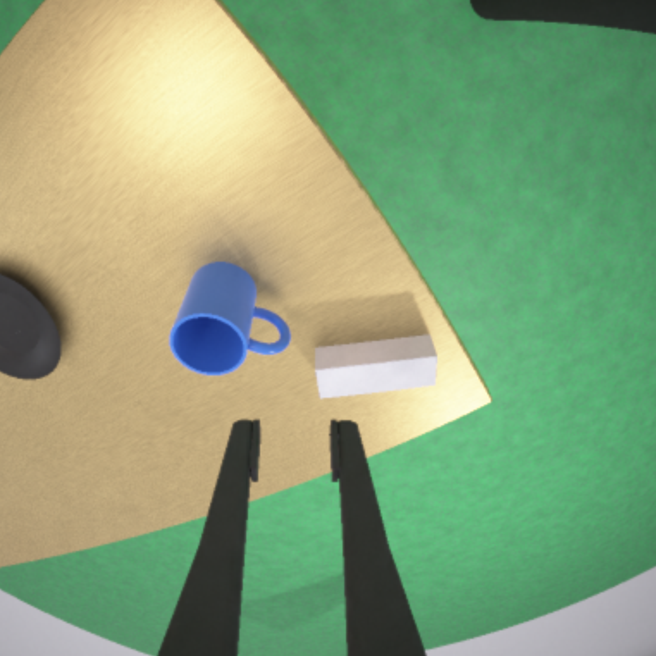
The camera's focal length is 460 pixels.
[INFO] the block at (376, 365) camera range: 44.5cm
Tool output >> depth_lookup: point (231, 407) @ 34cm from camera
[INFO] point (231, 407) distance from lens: 34cm
